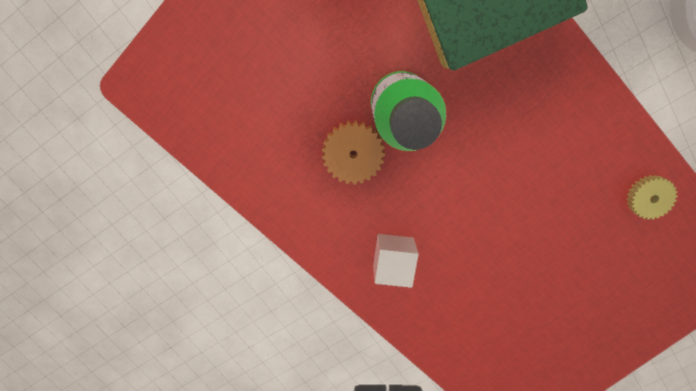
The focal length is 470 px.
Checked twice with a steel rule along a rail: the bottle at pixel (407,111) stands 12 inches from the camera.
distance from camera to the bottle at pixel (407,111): 12 inches
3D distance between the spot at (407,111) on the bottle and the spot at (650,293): 14 inches
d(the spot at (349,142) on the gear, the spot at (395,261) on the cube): 4 inches
